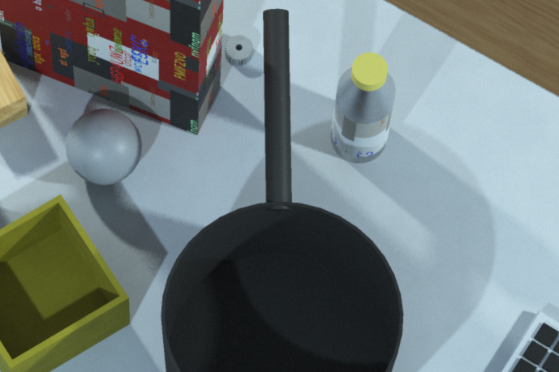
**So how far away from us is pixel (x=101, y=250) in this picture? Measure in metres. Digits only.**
2.53

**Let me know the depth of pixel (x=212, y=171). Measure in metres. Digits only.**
2.56

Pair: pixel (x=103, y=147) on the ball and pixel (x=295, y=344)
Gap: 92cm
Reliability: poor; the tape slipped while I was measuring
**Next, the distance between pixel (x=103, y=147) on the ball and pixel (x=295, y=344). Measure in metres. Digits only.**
0.24

